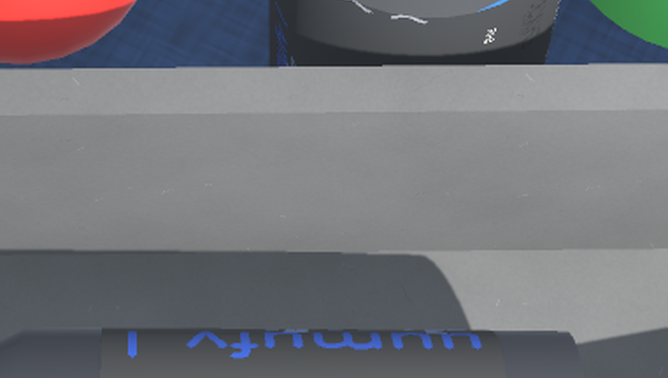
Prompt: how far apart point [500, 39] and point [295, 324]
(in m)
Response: 0.085 m

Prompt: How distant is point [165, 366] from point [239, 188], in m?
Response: 0.066 m

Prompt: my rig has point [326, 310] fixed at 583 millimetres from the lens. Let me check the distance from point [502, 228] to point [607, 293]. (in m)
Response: 0.031 m

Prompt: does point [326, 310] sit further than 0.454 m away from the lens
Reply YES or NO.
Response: YES

